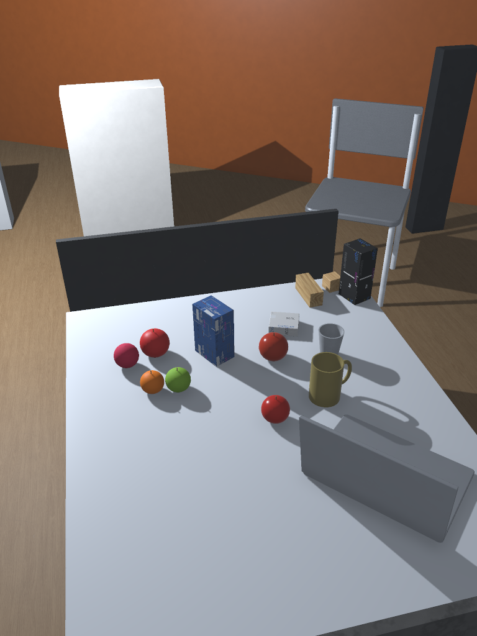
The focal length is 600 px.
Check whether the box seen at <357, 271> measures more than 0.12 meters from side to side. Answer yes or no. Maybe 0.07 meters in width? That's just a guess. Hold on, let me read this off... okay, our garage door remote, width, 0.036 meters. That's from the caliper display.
no

